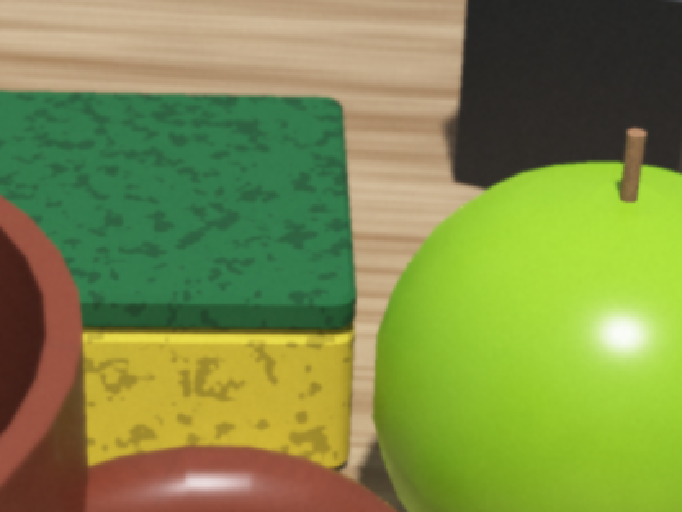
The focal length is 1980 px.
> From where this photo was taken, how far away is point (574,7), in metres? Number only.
0.378
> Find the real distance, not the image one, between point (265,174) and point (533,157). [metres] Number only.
0.079
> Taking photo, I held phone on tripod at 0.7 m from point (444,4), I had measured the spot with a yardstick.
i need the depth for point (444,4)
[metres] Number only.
0.7
